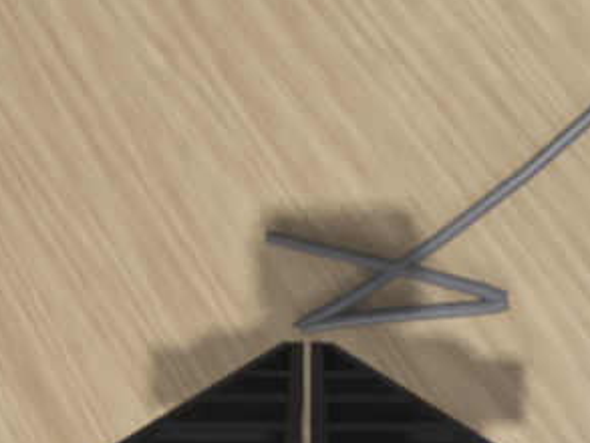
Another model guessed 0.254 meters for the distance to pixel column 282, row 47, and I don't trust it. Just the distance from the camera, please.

0.356 meters or so.

